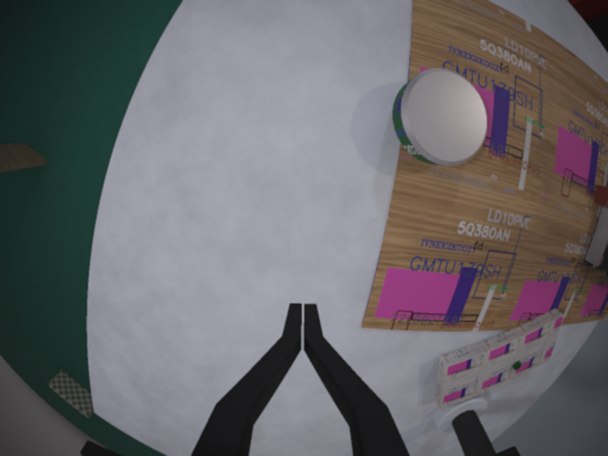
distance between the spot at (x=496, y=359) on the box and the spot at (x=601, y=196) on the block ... 0.276 metres
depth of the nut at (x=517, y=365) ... 0.263 metres
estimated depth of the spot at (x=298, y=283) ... 0.27 metres
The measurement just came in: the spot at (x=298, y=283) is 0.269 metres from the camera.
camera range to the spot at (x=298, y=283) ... 0.269 metres
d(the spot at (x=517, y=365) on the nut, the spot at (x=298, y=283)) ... 0.333 metres
